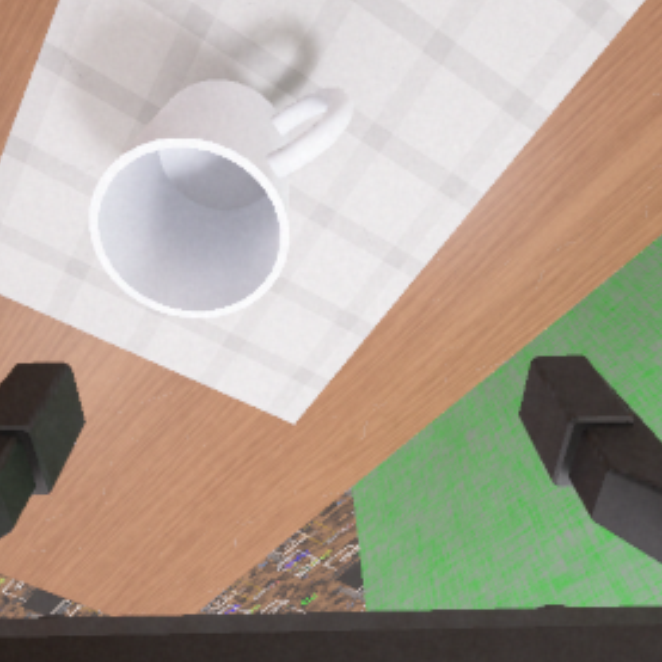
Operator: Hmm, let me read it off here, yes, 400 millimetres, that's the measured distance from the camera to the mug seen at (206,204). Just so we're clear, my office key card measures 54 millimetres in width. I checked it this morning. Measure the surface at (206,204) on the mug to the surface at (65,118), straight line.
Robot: 113 millimetres
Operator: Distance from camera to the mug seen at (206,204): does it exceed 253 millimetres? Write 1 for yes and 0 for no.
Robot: 1
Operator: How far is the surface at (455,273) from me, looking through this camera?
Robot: 457 millimetres from the camera.
